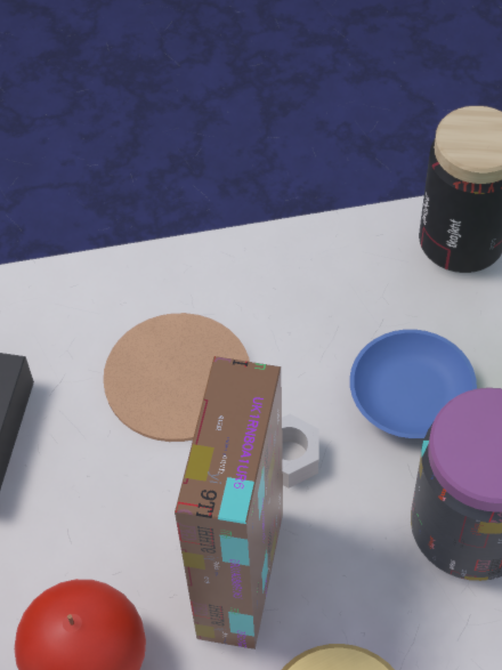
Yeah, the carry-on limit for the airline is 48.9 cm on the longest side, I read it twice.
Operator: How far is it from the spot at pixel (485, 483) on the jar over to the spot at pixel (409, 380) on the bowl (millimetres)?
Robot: 172
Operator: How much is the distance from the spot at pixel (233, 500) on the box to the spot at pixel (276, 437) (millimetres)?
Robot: 84
